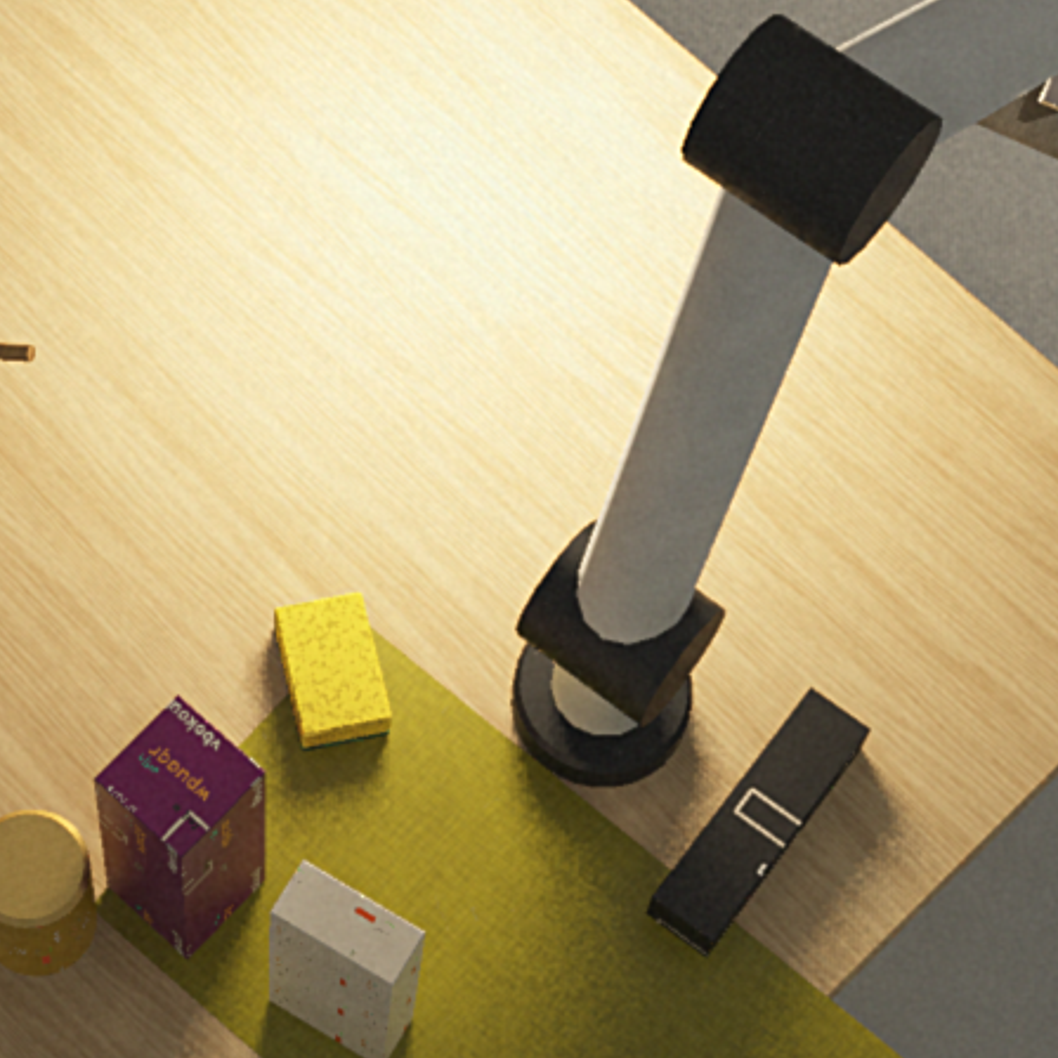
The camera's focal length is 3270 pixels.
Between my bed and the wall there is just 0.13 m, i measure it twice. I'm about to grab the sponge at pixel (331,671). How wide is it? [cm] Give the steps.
Distance from the camera: about 212.2 cm
Edges: (286, 681), (375, 661)
Span in the image = sqrt((375 - 286)^2 + (681 - 661)^2) = 91 px
Real span = distance from the camera * span in the image / focal length = 212.2 * 91 / 3270 = 5.9 cm
